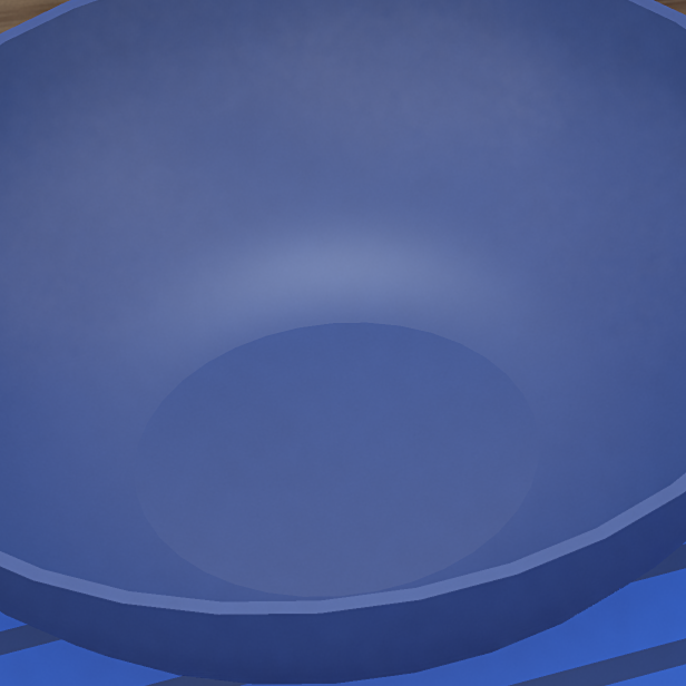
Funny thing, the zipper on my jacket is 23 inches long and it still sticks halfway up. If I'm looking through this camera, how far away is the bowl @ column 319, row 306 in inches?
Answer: 32.1 inches
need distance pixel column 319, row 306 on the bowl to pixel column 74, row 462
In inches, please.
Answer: 2.5 inches
